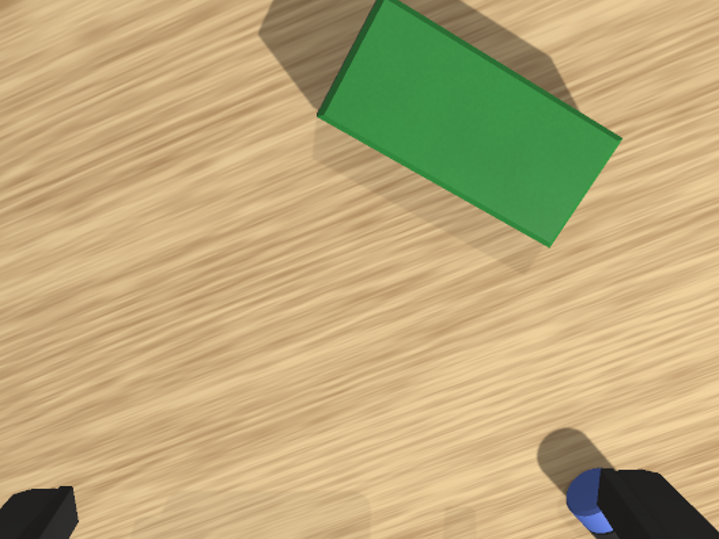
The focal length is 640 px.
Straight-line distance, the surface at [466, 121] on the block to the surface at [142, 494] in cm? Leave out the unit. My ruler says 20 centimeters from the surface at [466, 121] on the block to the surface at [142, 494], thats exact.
20
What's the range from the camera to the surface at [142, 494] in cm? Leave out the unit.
26.6
